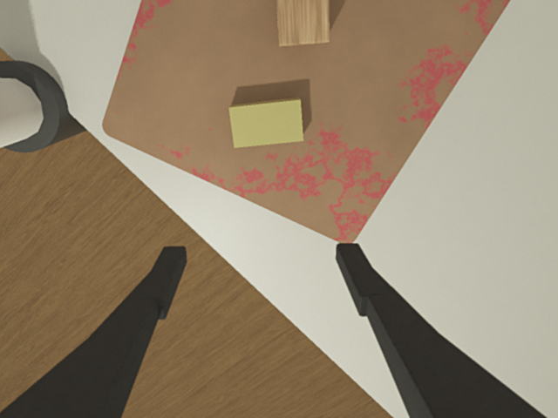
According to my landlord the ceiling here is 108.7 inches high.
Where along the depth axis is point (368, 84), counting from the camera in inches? 15.3 inches
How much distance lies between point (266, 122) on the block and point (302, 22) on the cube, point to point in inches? 3.7 inches
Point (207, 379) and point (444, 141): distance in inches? 47.7 inches
